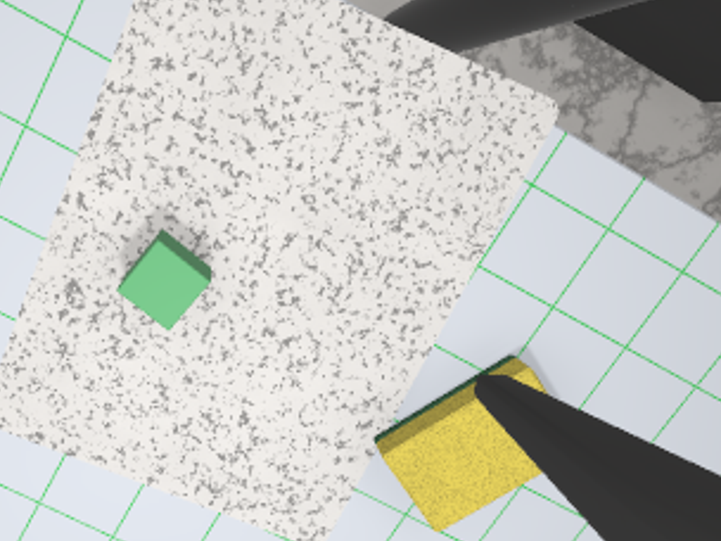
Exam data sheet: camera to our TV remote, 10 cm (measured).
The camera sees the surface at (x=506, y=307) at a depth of 44.7 cm.
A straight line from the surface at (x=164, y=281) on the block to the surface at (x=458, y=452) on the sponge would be 22.6 cm long.
